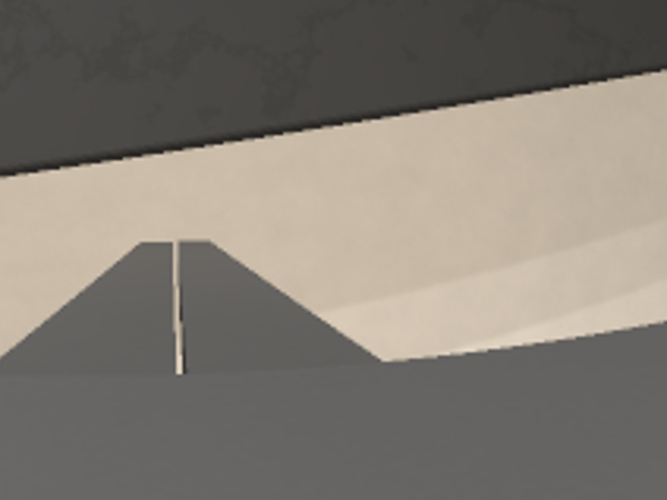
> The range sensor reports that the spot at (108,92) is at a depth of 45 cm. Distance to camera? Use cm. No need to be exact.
45 cm
